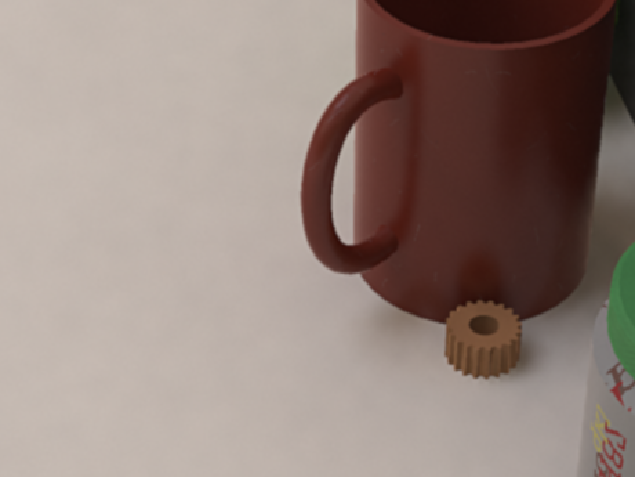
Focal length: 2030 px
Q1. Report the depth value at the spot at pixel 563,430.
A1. about 639 millimetres

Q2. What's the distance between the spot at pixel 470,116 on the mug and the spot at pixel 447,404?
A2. about 93 millimetres

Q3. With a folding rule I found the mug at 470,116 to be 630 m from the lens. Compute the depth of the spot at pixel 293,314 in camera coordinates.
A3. about 683 millimetres

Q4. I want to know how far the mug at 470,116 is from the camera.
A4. It looks closer to 626 millimetres, so I'd double-check that 630 m.

